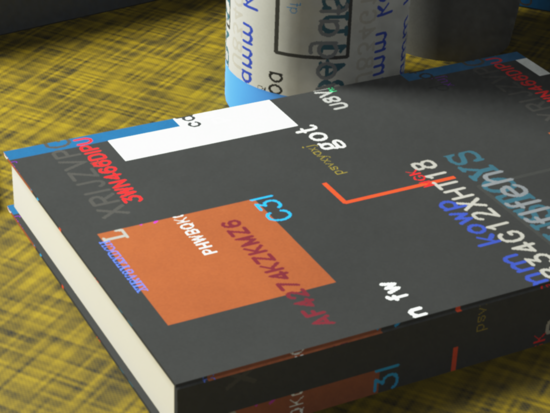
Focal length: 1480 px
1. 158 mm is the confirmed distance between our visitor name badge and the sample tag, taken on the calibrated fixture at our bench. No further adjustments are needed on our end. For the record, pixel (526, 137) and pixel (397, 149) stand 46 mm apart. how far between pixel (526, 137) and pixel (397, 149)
It comes to 46 mm.
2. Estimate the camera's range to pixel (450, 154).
The depth is 489 mm.
